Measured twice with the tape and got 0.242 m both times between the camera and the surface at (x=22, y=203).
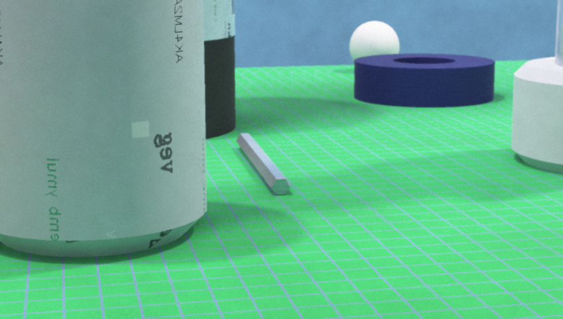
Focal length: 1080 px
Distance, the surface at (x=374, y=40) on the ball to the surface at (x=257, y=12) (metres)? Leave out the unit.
0.335
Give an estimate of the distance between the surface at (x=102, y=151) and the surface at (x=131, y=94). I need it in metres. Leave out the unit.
0.014
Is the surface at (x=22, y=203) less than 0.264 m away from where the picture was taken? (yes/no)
yes
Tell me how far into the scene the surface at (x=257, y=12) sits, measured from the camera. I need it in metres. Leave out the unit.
0.907
